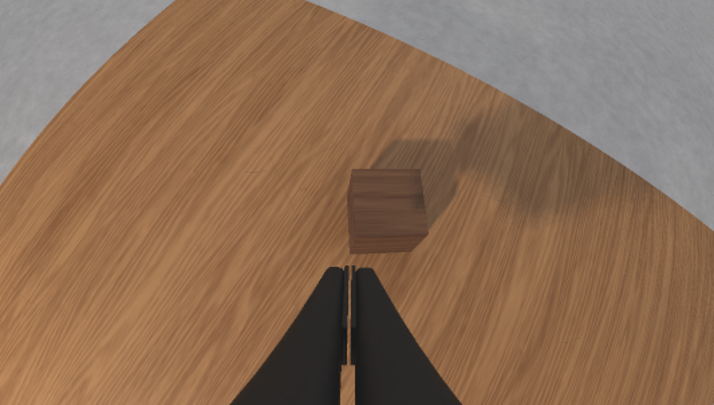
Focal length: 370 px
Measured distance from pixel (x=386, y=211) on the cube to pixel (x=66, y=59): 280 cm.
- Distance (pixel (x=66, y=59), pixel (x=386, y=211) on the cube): 280 cm
